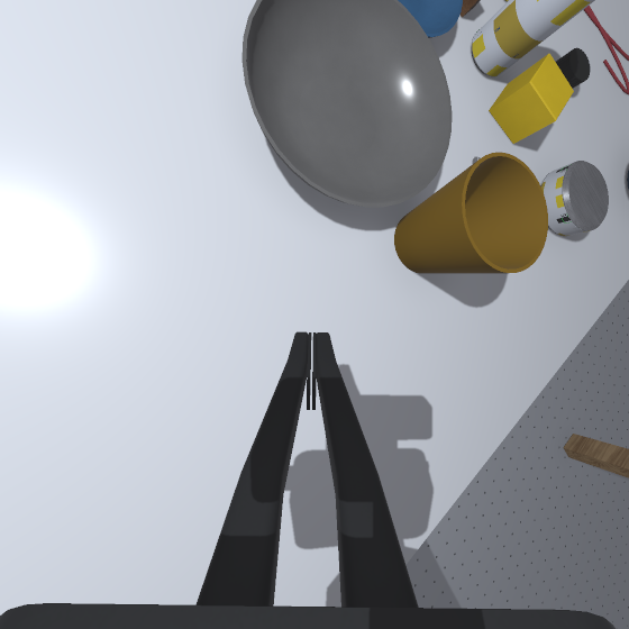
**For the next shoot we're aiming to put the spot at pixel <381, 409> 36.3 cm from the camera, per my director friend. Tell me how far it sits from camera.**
About 32.2 cm.

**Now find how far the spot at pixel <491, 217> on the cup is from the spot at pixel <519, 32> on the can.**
About 19.9 cm.

